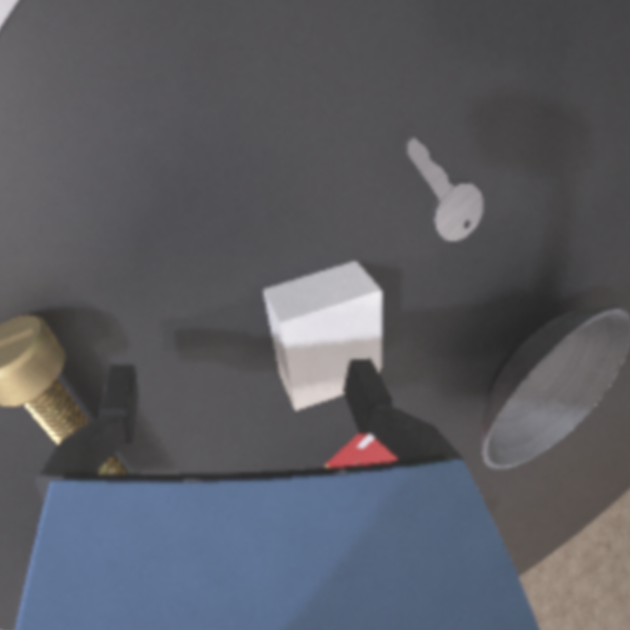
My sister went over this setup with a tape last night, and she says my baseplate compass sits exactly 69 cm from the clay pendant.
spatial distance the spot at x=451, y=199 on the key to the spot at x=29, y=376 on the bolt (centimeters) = 16.2
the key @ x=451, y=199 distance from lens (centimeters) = 17
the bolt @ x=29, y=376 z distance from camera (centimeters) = 11.8
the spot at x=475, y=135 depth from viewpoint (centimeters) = 16.2
